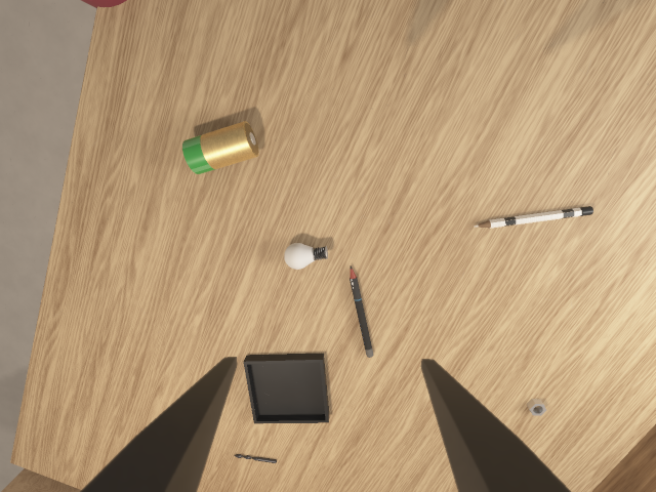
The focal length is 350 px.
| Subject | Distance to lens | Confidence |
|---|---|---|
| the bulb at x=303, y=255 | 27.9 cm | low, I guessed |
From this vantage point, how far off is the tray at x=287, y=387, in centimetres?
41.9
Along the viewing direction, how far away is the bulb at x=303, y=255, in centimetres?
34.6
